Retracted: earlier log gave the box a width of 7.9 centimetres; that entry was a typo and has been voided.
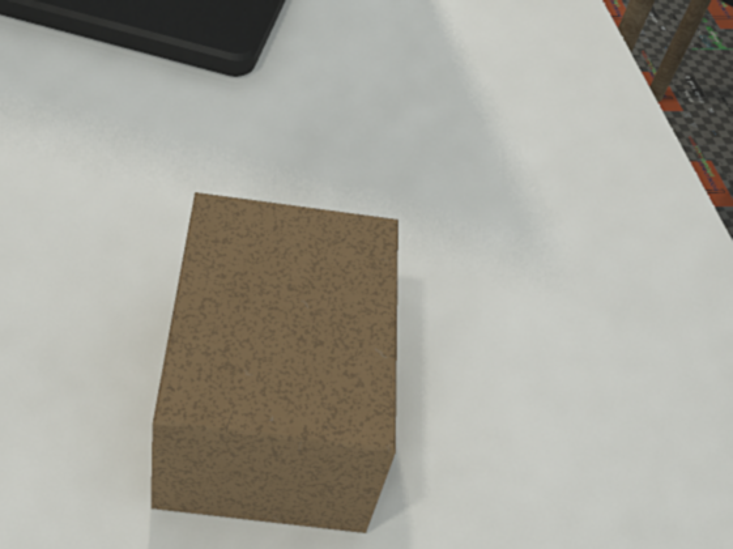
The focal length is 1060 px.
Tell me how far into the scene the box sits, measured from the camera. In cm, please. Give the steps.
Physical size ≈ 6.4 cm
Edge pixels: (166, 349), (396, 378)
Size in pixels = √((396 − 166)² + (378 − 349)²) = 232 px
Distance from the camera = focal length × physical size ÷ size in pixels = 1060 × 6.4 ÷ 232 = 29.2 cm
